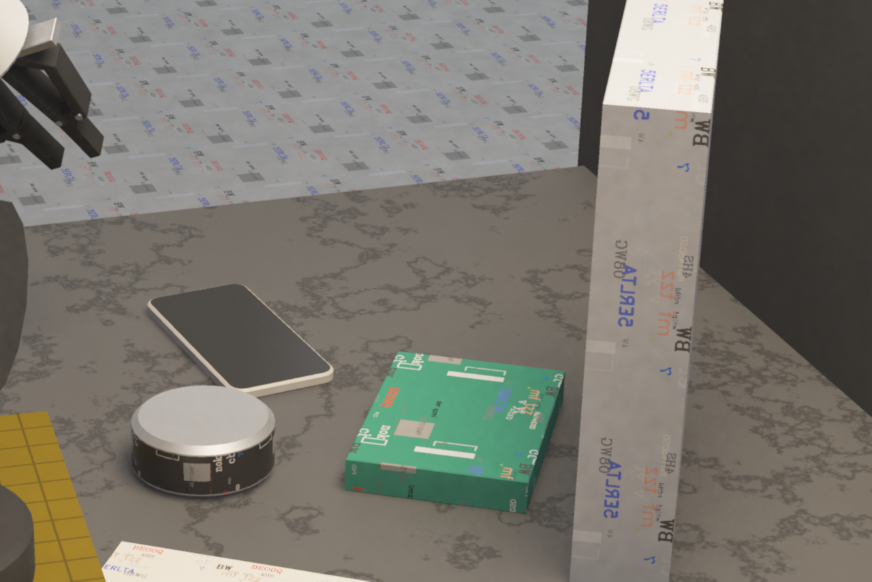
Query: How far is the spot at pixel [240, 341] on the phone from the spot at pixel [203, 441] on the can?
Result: 0.19 metres
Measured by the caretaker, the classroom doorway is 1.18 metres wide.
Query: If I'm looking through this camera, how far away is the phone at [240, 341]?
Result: 1.56 metres
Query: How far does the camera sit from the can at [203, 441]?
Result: 1.38 metres
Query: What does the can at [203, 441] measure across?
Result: 0.08 metres
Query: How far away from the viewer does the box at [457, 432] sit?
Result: 1.43 metres
